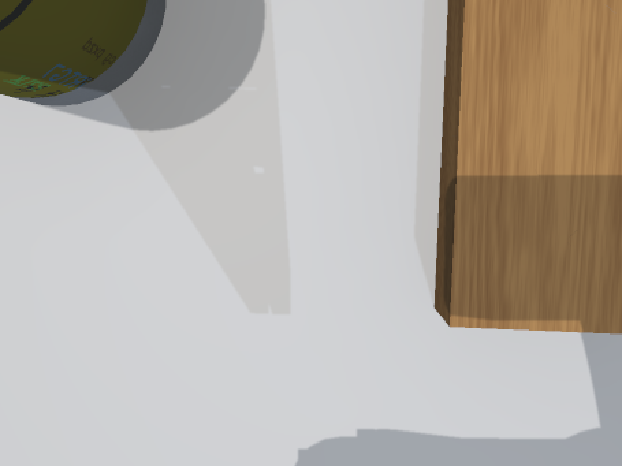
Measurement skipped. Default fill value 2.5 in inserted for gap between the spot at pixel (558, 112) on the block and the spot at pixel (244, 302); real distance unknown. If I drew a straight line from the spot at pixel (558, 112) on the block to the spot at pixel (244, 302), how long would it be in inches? 3.7 in.
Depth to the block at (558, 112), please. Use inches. 5.6 in.
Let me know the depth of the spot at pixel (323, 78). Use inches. 6.6 in.
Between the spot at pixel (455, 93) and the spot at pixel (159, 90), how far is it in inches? 3.1 in.
